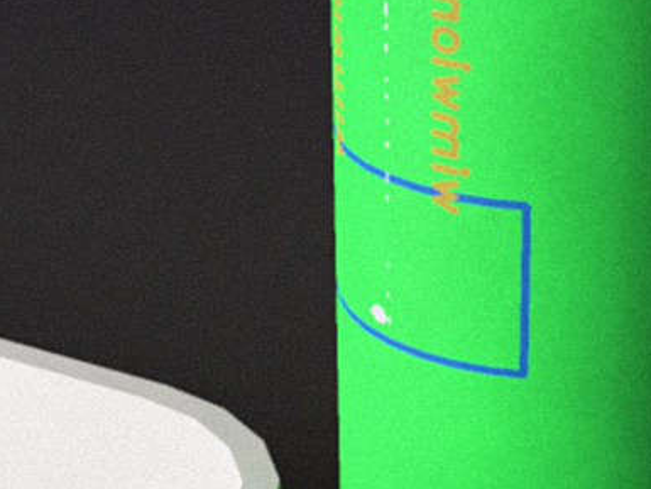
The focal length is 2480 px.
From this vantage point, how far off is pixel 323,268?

Somewhere near 465 mm.

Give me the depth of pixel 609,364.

Close to 277 mm.

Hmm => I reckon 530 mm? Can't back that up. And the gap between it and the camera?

Looks like 277 mm.

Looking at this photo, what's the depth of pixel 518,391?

Approximately 279 mm.

